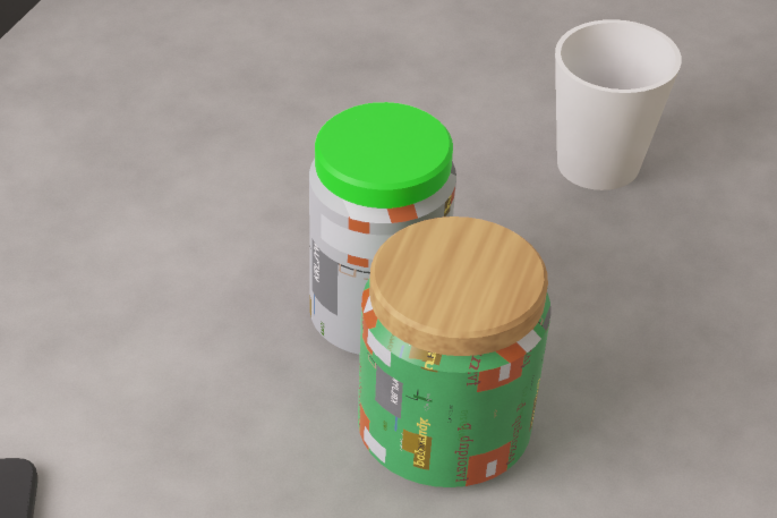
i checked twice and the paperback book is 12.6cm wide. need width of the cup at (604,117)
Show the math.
Distance ≈ 82.1 cm
Edges: (556, 83), (657, 123)
Apparent size = √((657 - 556)² + (123 - 83)²) = 109 px
Focal length ≈ 1490 px
Real size = distance × apparent size / focal length = 82.1 × 109 / 1490 = 6.0 cm
